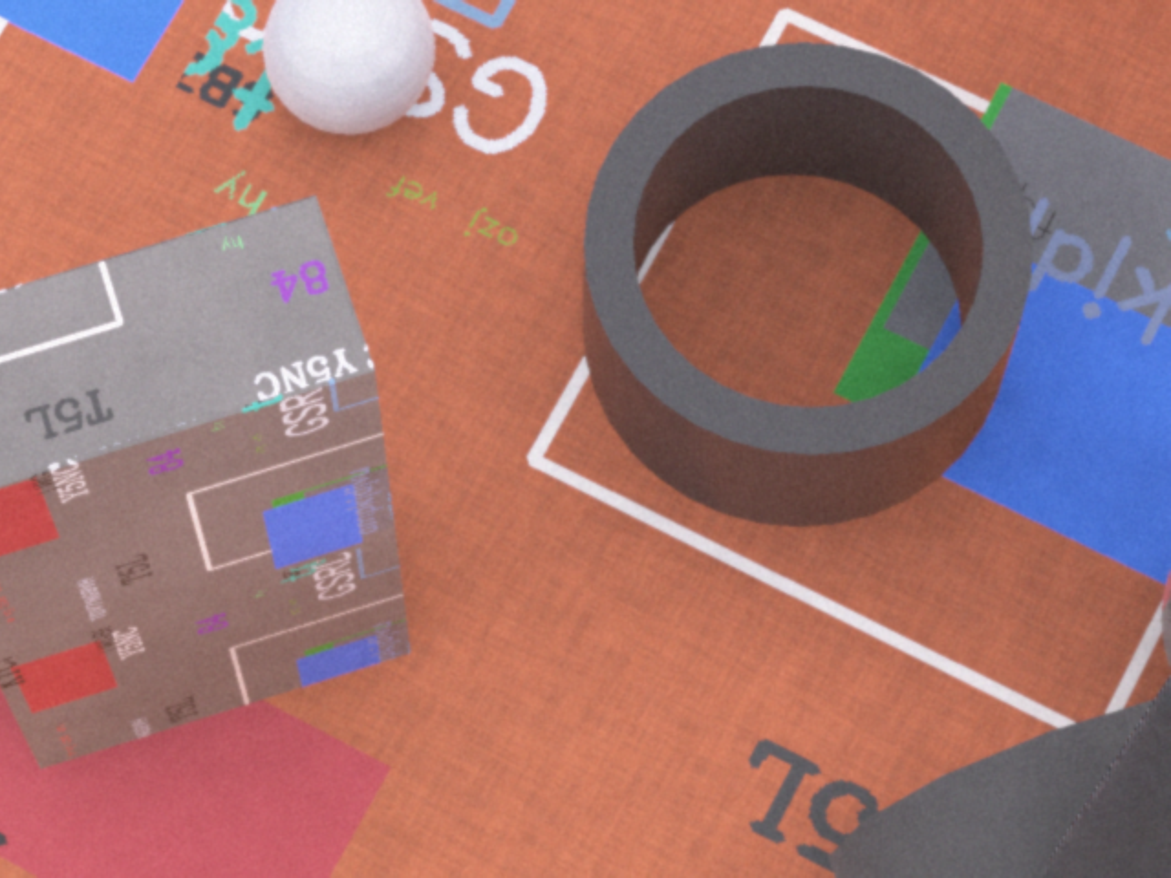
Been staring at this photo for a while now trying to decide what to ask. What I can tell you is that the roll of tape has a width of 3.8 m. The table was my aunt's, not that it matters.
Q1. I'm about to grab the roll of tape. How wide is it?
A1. I think there's been a mix-up: it looks like 3.8 inches, not 3.8 m.

